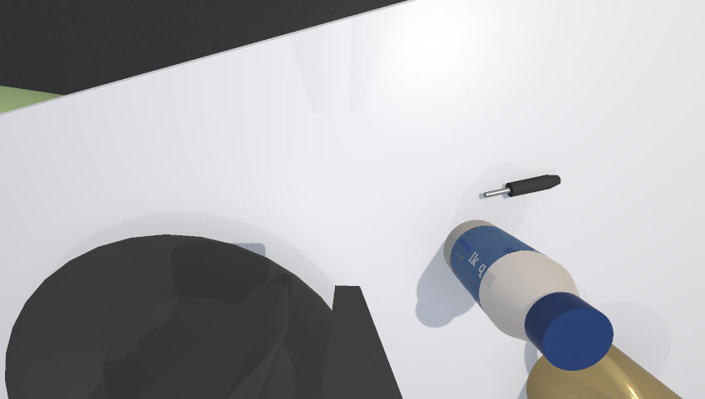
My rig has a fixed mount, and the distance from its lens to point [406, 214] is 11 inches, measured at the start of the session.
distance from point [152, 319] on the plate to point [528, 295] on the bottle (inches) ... 13
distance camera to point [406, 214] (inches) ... 11
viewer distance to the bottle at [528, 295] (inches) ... 7
